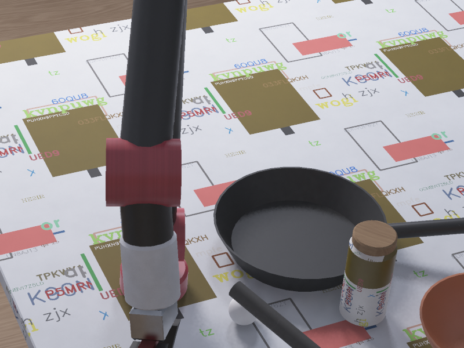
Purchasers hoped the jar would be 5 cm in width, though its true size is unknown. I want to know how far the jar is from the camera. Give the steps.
Actual size ≈ 6.0 cm
Edges: (345, 269), (392, 277)
Size in pixels = √((392 − 345)² + (277 − 269)²) = 48 px
Focal length ≈ 1250 px
Distance = focal length × actual size ÷ size in pixels = 1250 × 6.0 ÷ 48 = 156.2 cm
